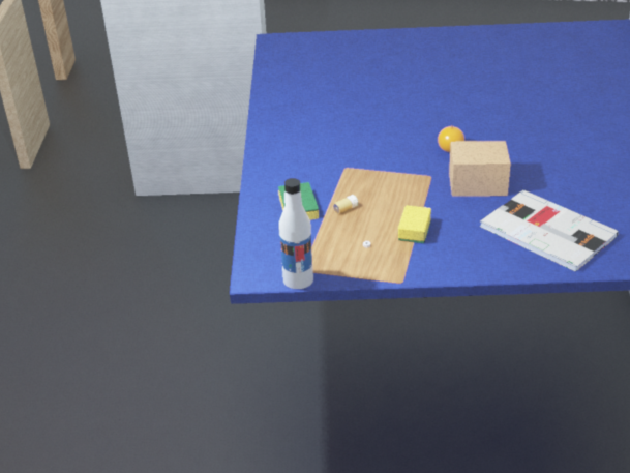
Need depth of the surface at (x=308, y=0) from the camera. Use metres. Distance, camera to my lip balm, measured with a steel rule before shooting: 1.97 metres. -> 4.92 metres
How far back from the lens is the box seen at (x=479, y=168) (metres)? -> 2.07 metres
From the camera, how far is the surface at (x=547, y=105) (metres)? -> 2.44 metres
